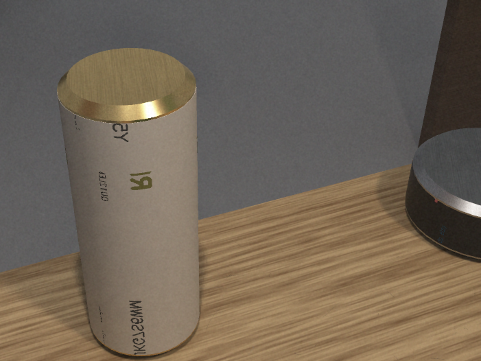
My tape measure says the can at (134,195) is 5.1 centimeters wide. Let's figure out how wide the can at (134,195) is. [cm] 5.1
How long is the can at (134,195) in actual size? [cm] 13.8
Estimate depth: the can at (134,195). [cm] 29.2
